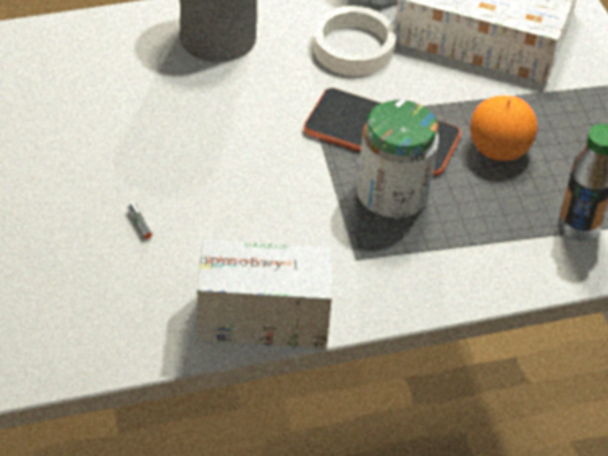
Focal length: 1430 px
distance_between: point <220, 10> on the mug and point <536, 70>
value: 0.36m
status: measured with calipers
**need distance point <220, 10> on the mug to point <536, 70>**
0.36m

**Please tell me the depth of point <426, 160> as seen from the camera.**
1.42m

